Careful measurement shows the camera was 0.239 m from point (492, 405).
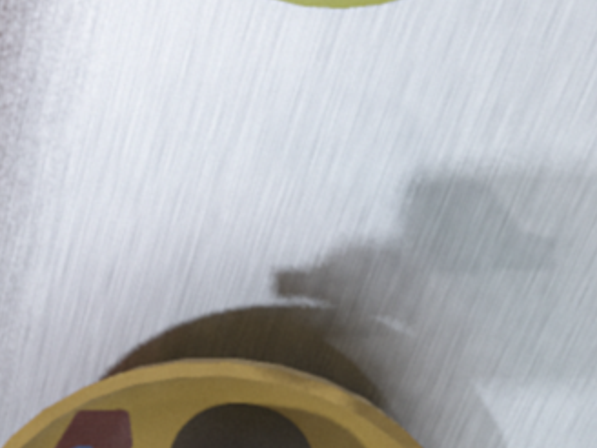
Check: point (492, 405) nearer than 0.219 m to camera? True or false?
False

